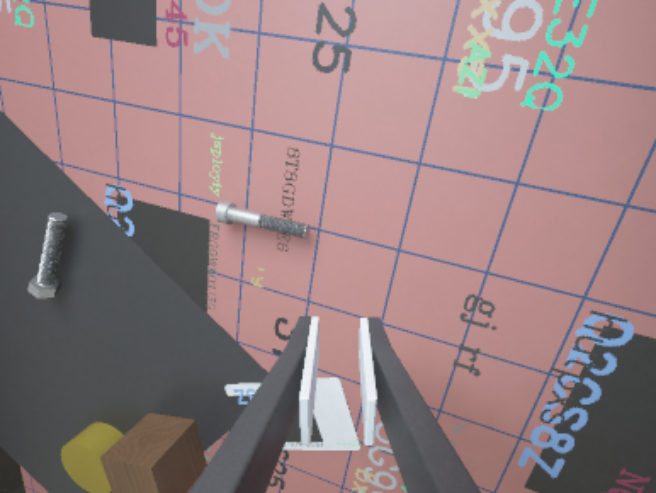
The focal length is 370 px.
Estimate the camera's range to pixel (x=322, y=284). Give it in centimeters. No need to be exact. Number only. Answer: 21
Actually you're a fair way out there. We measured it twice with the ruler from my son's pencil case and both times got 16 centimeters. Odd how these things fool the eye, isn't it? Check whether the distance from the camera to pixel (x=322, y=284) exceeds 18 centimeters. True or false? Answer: False.
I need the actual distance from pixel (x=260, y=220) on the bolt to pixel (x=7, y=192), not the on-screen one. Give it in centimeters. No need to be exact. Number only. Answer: 15
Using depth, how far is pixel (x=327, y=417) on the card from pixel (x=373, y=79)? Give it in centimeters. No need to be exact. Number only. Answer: 15
